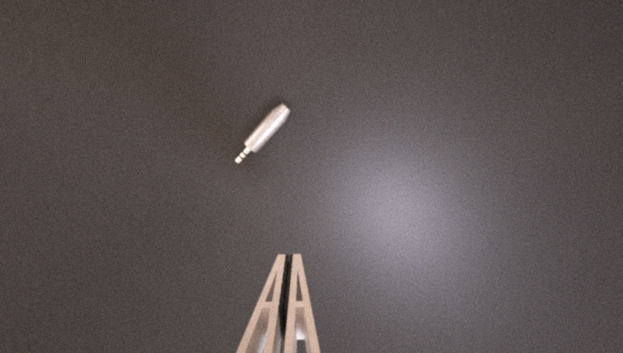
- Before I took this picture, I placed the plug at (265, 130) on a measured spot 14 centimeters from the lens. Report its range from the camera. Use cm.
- The plug at (265, 130) has a depth from the camera of 14 centimeters.
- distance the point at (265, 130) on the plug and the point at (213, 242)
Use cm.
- The segment joining the point at (265, 130) on the plug and the point at (213, 242) has a length of 9.8 centimeters.
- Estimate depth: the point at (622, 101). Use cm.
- The depth of the point at (622, 101) is 14.1 centimeters.
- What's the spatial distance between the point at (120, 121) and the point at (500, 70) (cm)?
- The direct distance between the point at (120, 121) and the point at (500, 70) works out to 23 centimeters.
